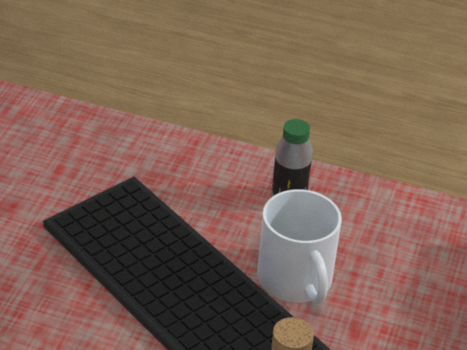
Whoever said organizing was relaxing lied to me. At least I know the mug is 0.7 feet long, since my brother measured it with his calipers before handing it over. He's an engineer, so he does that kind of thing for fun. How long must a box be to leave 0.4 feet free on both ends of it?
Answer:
1.5 feet.
